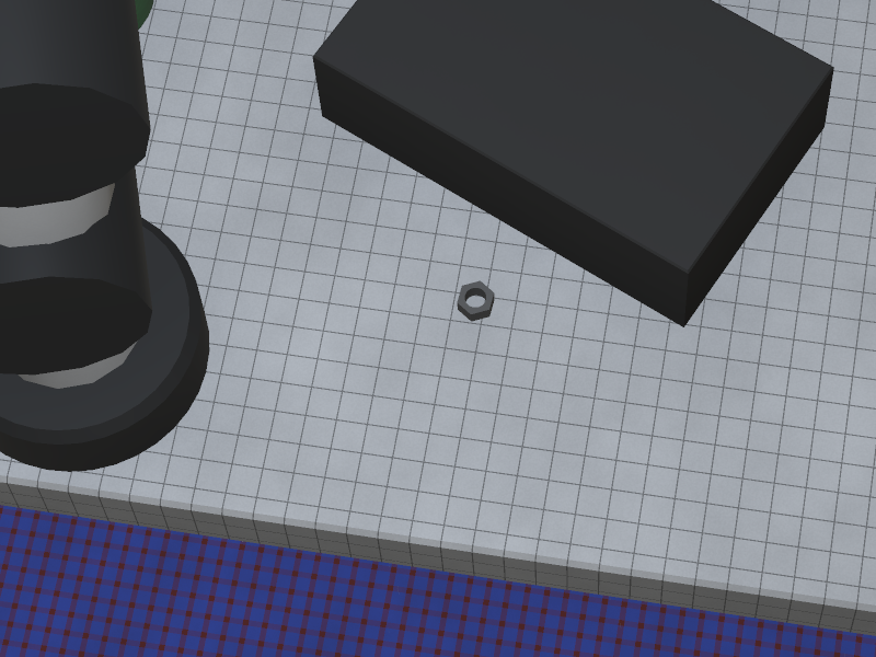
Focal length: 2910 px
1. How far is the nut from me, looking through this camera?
The depth is 112.5 cm.
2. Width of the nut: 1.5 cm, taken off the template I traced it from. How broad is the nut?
1.5 cm
